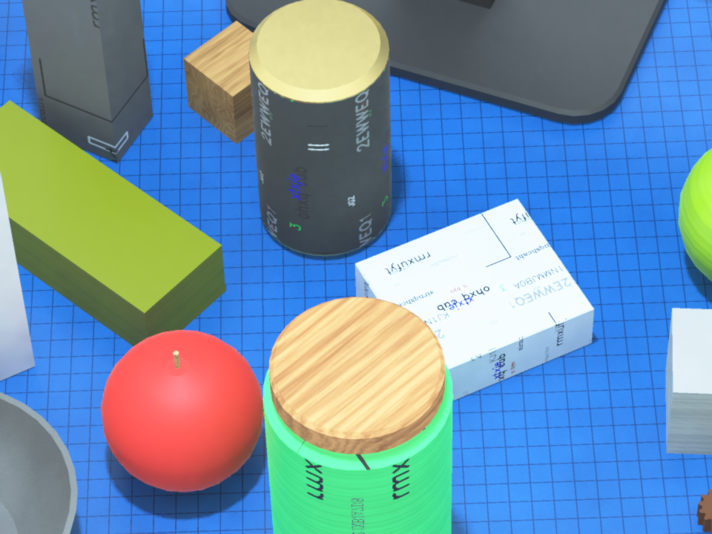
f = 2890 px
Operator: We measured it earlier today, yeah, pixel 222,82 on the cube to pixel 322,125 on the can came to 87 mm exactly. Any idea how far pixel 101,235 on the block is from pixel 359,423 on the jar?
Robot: Straight line: 186 mm.
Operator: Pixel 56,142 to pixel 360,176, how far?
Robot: It comes to 115 mm.
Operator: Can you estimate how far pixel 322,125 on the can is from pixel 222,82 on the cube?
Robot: 87 mm
